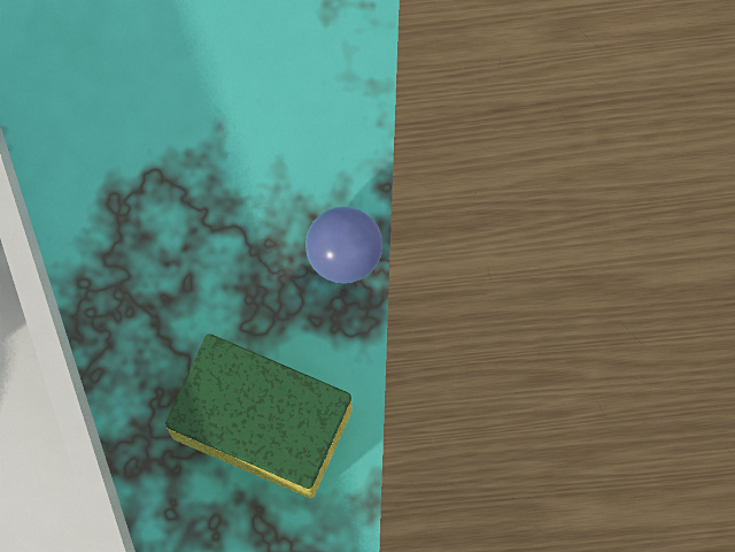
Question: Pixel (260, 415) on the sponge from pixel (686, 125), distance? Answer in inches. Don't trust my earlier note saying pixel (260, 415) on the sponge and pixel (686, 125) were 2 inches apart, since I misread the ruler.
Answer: 40.6

